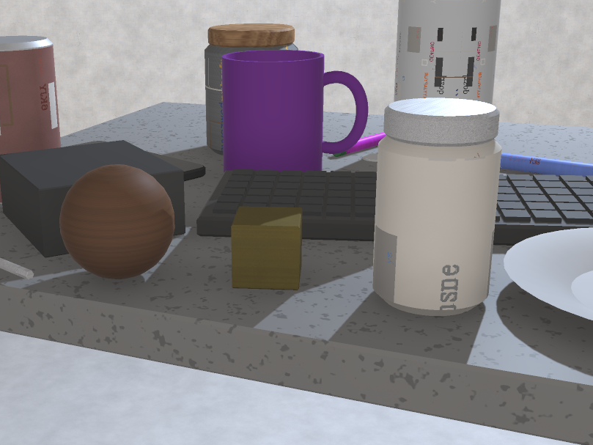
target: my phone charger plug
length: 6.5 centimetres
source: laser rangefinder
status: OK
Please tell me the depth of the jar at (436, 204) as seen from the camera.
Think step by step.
Real size ~ 11.3 cm
Edges: (432, 315), (441, 98)
Size in pixels = sqrt((441 - 432)**2 + (315 - 98)**2) = 217 px
Focal length ~ 860 px
Distance from the camera = focal length * real size / size in pixels = 860 * 11.3 / 217 = 44.8 cm
